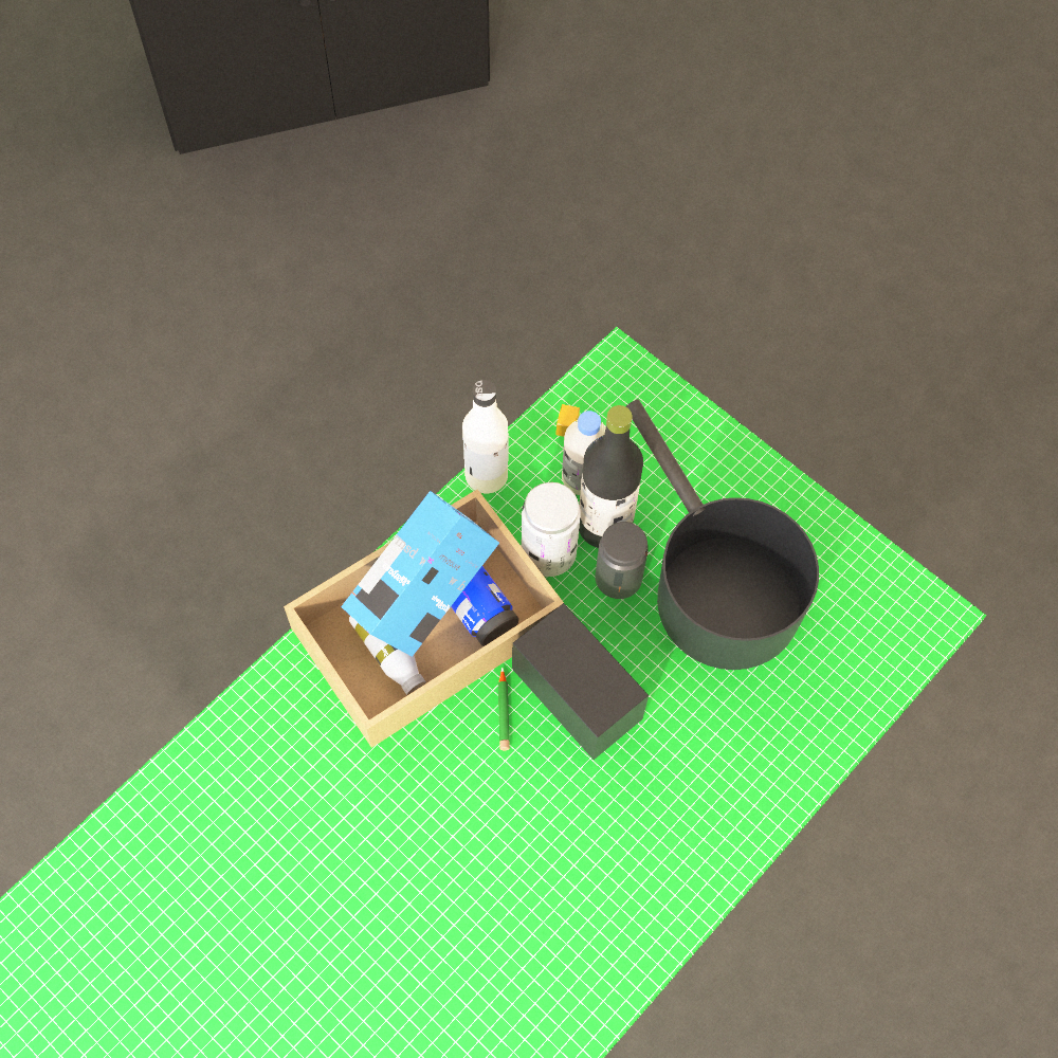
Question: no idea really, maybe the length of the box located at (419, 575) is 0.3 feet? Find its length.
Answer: about 0.6 feet

